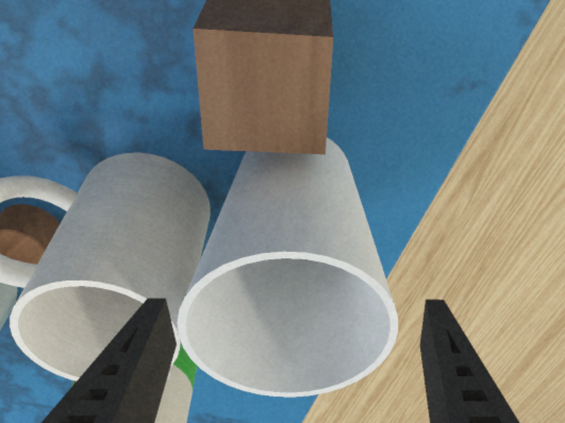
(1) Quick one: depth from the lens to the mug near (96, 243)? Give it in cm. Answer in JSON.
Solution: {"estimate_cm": 23.5}
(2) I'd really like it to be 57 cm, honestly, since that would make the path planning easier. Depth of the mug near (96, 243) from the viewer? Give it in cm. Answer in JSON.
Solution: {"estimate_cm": 23.5}
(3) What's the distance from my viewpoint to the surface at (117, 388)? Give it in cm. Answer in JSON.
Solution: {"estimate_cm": 10.7}
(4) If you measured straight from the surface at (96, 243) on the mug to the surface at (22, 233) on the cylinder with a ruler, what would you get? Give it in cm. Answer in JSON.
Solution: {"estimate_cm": 8.3}
